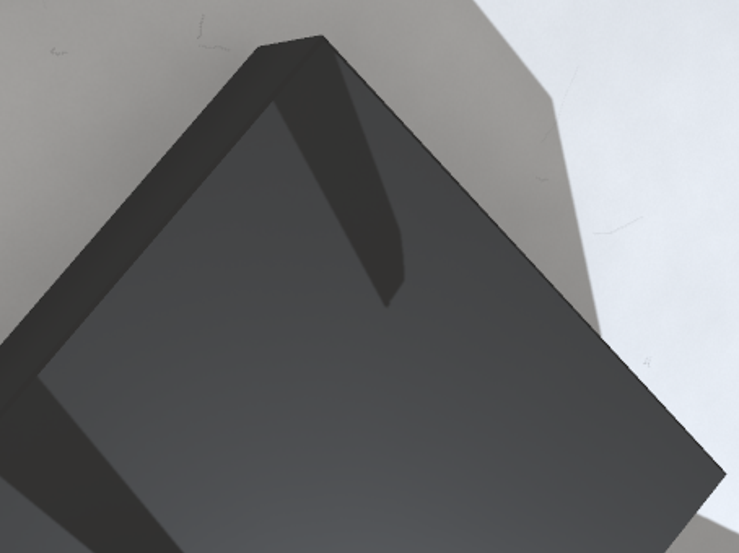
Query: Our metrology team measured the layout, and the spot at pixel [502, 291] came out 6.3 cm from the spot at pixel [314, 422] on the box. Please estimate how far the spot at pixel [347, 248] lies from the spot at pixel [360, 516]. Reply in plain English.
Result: It comes to 7.6 cm.
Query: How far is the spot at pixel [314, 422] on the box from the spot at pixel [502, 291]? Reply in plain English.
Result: I get 6.3 cm.
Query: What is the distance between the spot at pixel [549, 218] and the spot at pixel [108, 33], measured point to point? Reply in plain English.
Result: I get 16 cm.
